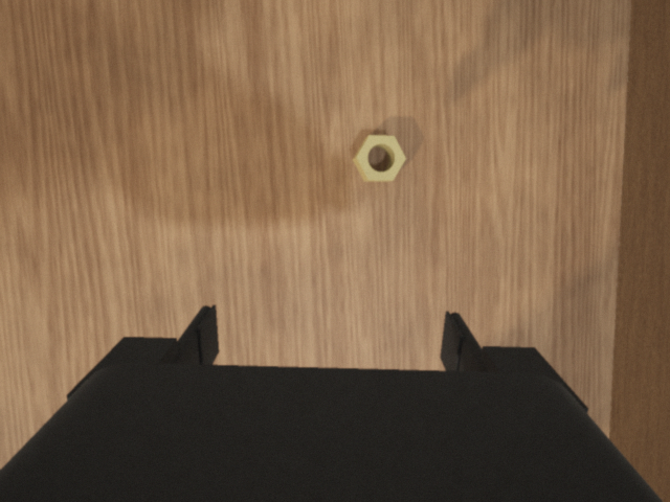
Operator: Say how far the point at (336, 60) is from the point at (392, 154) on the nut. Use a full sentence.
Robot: In the real scene, the point at (392, 154) on the nut and the point at (336, 60) are separated by 65 millimeters, point to point.
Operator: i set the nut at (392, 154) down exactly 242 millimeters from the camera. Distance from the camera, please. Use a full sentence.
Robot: The camera sees the nut at (392, 154) at a depth of 242 millimeters.
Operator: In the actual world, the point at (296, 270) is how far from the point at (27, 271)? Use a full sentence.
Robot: The 3D distance between the point at (296, 270) and the point at (27, 271) comes to 154 millimeters.
